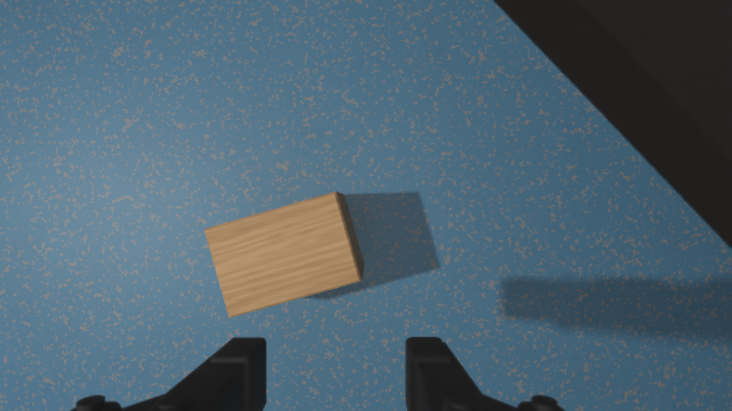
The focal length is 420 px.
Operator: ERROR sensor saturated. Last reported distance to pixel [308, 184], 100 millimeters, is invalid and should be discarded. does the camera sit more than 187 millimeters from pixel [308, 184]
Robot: yes
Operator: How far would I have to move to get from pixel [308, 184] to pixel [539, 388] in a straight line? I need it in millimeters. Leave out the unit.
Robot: 187
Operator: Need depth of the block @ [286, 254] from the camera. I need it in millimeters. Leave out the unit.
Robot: 202
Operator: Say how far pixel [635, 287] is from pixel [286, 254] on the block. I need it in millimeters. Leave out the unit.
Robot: 209
